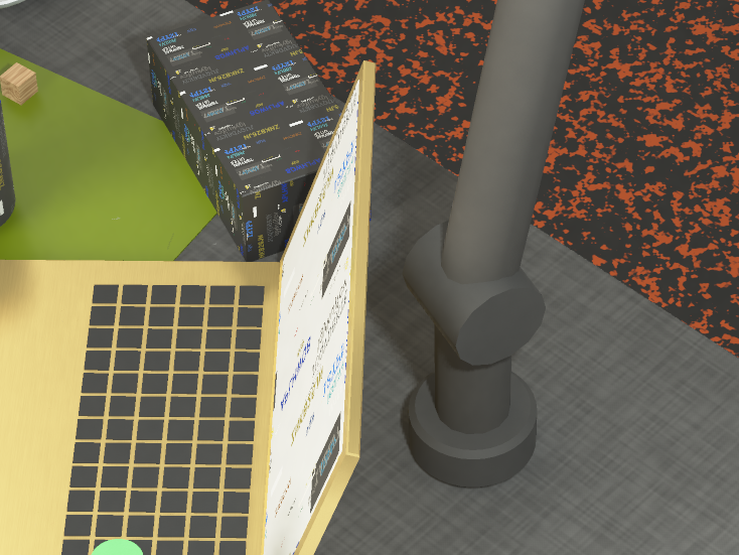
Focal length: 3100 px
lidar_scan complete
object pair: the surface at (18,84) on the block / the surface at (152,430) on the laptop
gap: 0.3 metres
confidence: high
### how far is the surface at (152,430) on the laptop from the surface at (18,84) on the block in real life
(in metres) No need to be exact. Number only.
0.3

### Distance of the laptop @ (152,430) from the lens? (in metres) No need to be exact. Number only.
1.8

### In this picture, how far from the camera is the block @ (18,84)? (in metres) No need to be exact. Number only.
2

